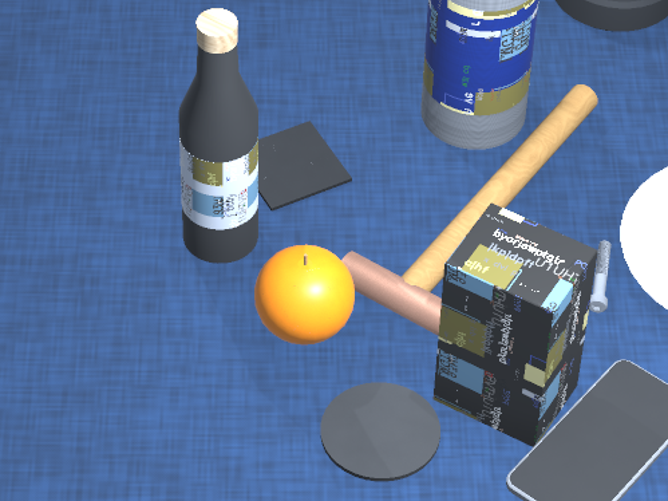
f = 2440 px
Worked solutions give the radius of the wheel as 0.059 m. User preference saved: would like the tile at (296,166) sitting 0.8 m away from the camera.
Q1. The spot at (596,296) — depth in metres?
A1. Approx. 1.89 m.

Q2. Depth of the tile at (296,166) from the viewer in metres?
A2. Approx. 1.99 m.

